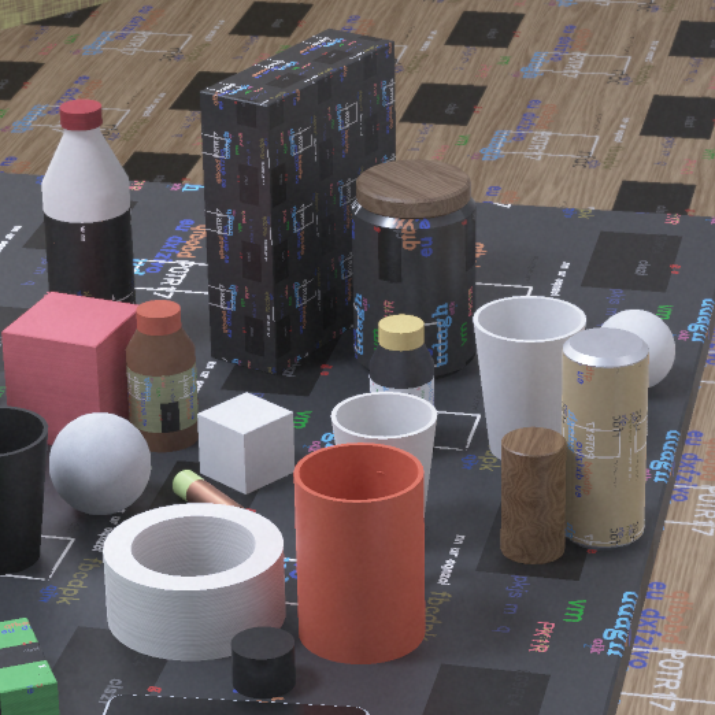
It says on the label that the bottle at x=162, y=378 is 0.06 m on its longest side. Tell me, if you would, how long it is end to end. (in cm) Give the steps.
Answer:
Actual size: about 6.0 cm (your figure)
No estimate is needed, so the answer is 6.0 cm.
